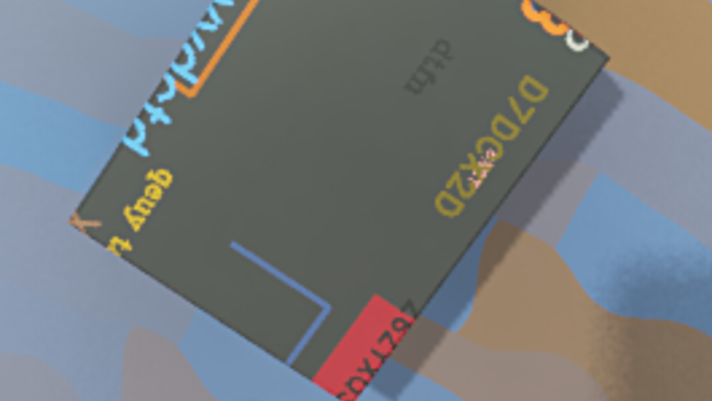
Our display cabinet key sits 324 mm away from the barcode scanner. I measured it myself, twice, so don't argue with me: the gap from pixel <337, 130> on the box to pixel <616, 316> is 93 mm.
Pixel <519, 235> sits 292 mm from the camera.
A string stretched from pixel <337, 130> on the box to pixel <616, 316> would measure 93 mm.
